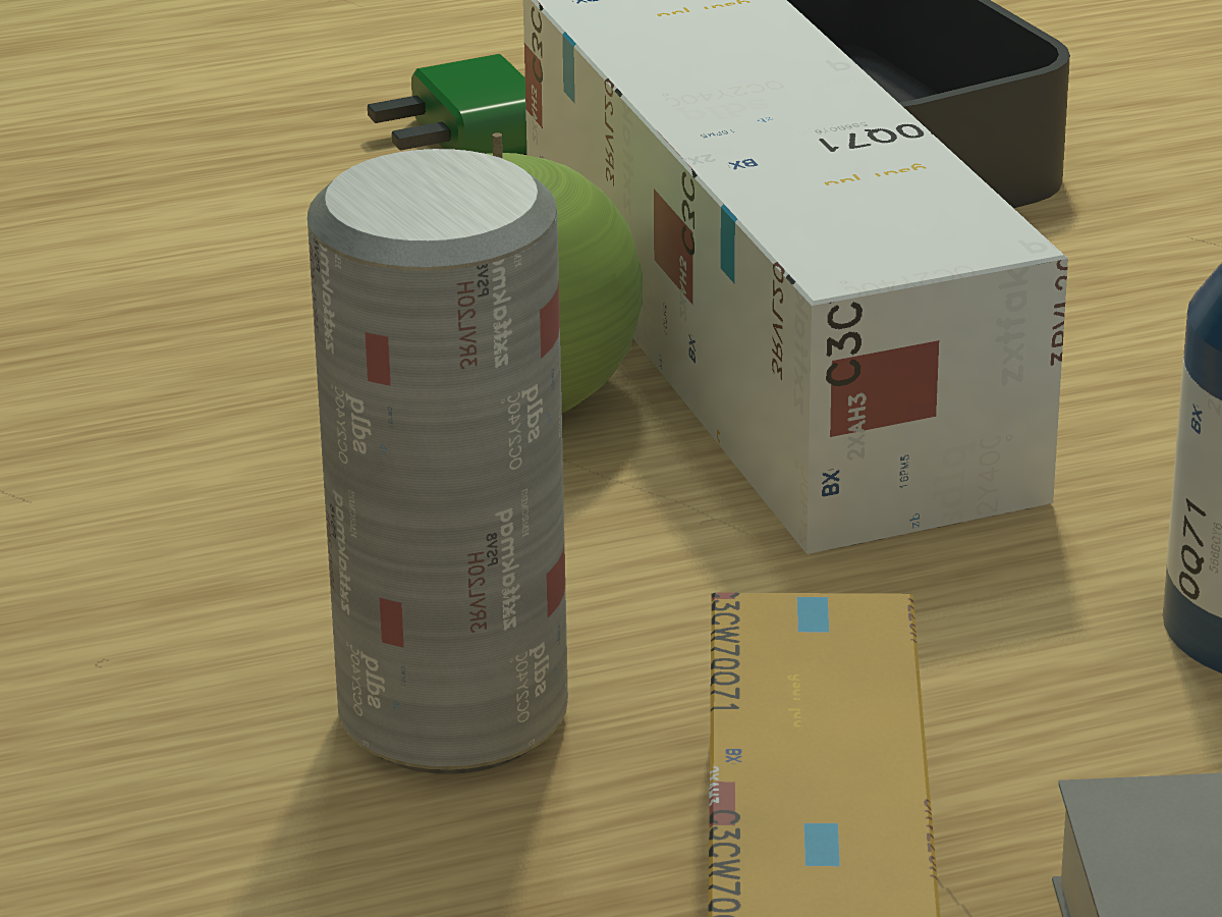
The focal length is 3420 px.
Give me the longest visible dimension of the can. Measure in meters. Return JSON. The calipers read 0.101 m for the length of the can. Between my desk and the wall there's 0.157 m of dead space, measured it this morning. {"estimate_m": 0.101}
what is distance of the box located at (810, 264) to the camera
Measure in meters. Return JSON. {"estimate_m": 0.601}
